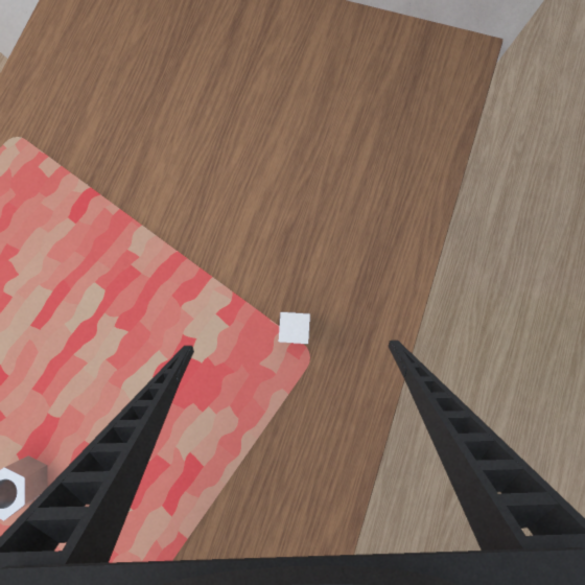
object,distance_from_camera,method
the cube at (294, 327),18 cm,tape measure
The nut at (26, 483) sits 18 cm from the camera.
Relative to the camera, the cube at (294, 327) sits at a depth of 18 cm.
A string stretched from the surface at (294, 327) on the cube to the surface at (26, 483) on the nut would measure 23 cm.
